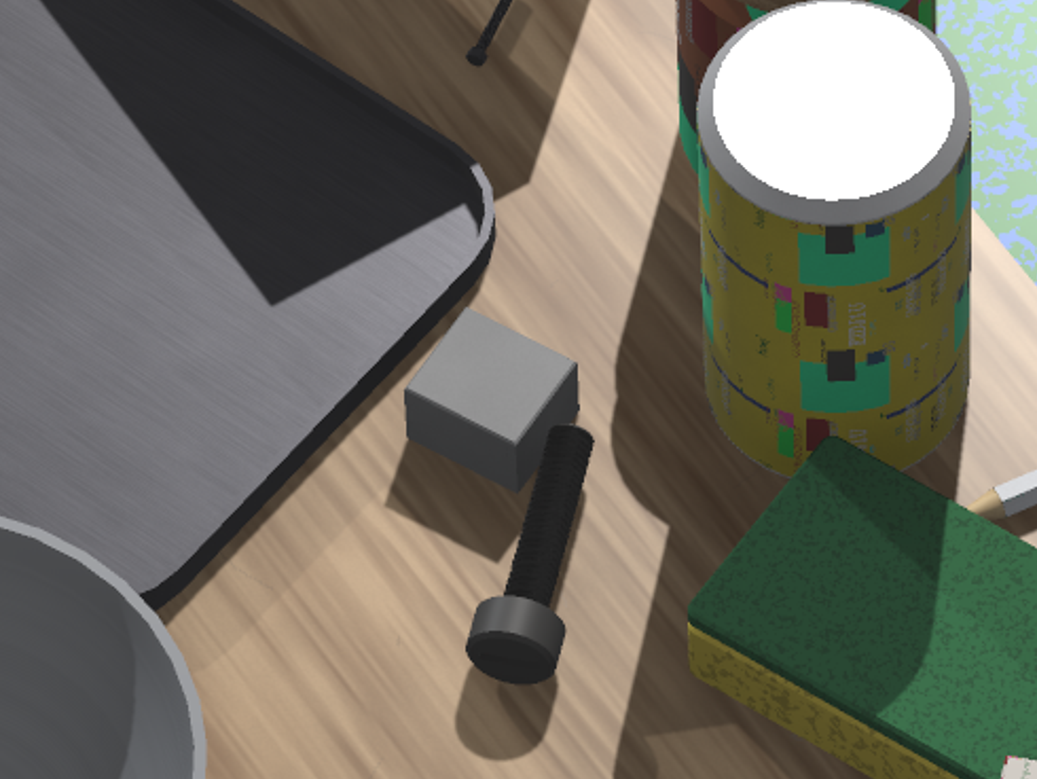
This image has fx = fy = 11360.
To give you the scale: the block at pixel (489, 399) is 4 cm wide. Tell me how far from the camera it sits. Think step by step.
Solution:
Physical span: about 4.0 cm (from the question)
Opposite edges: (421, 365), (548, 428)
Apparent span = sqrt((548 - 421)^2 + (428 - 365)^2) = 142 px
Depth = focal length * physical span / apparent span = 11360 * 4.0 / 142 = 320.0 cm
